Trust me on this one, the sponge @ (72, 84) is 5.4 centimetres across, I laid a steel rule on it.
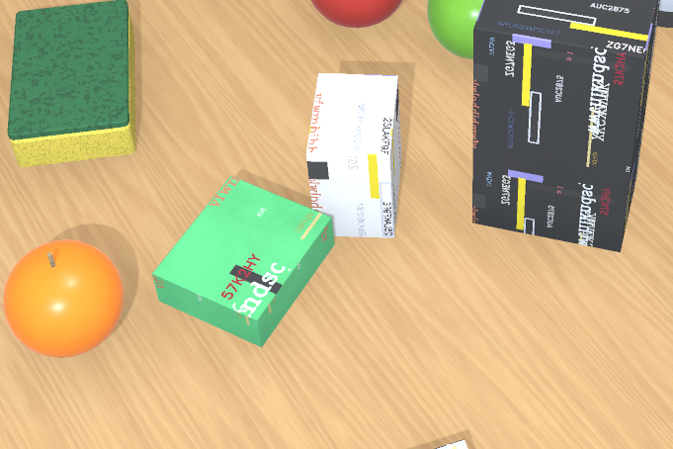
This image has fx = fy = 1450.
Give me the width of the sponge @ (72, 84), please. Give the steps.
True size ~ 5.4 cm (as stated)
There's nothing to calculate: the width is 5.4 cm.
